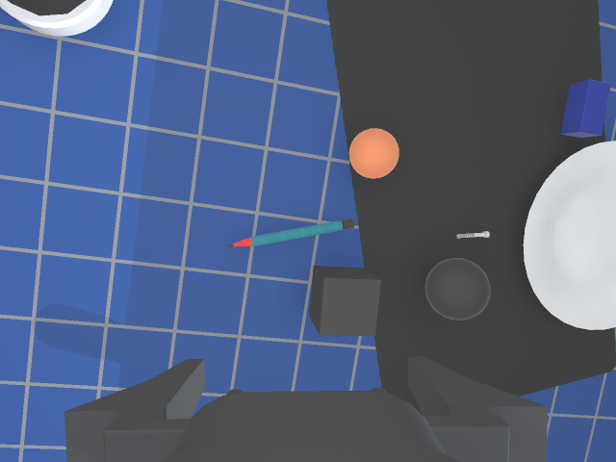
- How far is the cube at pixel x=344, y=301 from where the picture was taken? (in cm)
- 35.2 centimeters
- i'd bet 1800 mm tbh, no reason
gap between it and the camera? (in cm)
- 35.2 centimeters
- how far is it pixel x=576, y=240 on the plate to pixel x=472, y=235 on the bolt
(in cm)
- 11.7 centimeters
